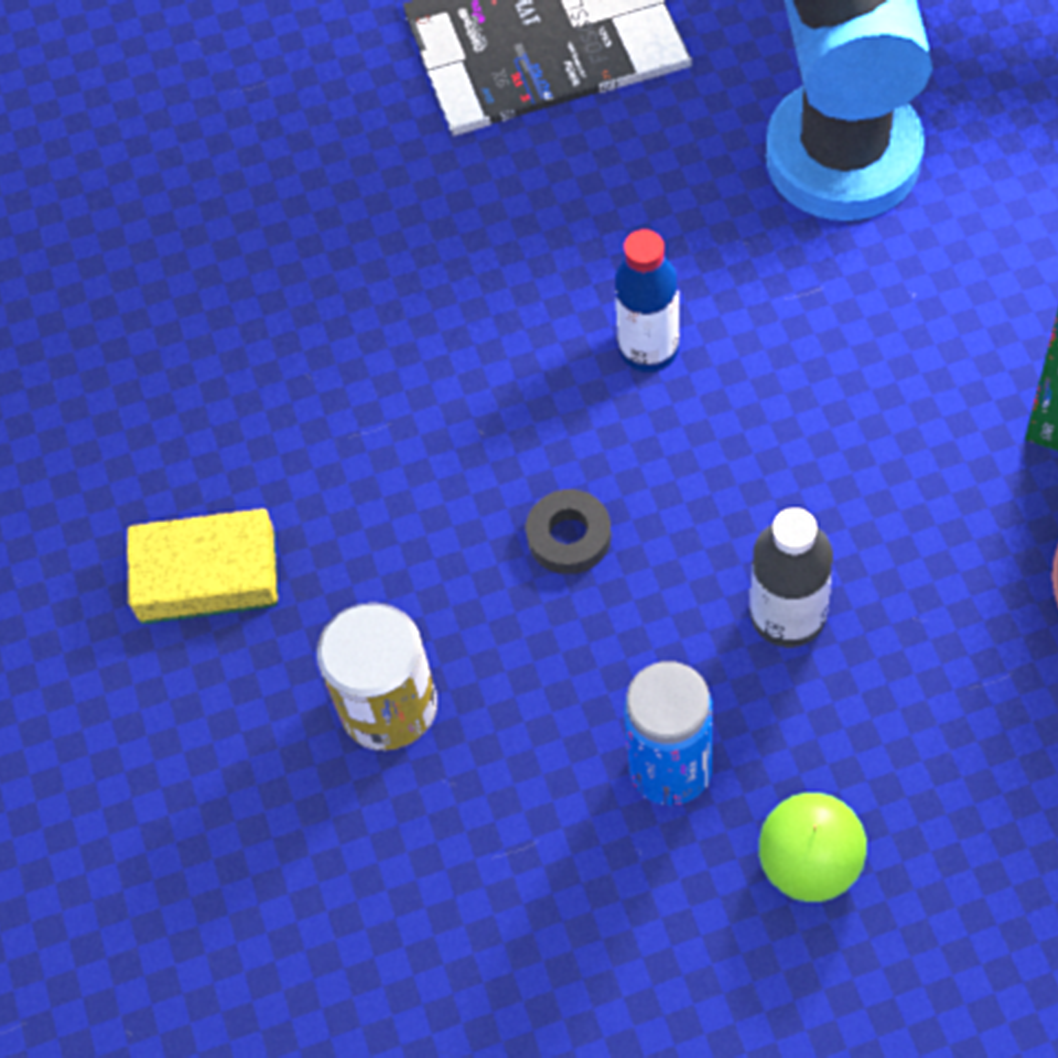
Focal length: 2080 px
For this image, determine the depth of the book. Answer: 188 centimeters
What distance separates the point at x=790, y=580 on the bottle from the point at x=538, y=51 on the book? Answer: 63 centimeters
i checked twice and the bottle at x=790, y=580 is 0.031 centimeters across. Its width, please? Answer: That 0.031 centimeters doesn't fit this picture. I'd estimate 6 centimeters.
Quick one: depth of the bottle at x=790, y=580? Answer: 152 centimeters
